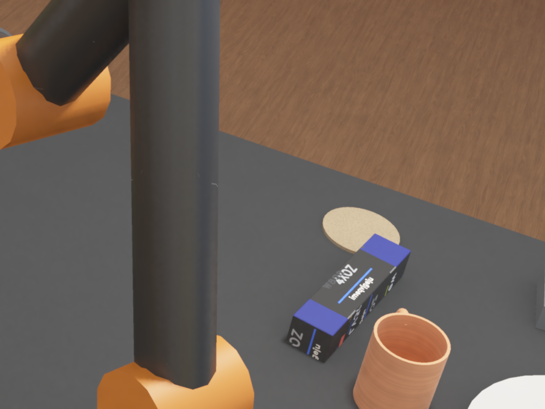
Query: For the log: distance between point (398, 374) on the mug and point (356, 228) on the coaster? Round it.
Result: That's roughly 34 cm.
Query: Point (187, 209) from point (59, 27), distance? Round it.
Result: roughly 17 cm
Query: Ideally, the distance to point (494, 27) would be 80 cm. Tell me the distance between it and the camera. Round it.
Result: I'd estimate 439 cm.
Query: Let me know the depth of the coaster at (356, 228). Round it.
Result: Roughly 158 cm from the viewpoint.
